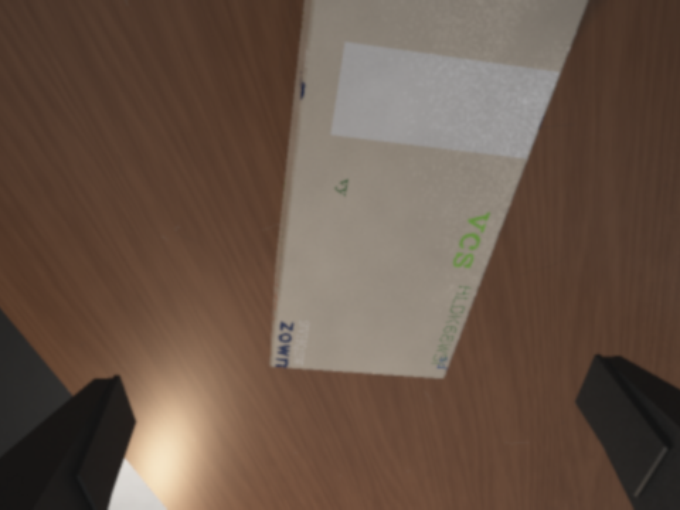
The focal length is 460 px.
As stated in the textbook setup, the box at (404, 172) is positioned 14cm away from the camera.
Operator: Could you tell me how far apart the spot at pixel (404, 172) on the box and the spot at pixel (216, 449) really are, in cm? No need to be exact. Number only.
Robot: 26
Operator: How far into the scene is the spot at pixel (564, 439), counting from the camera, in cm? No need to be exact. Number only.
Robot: 34
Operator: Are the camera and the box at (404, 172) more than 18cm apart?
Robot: no
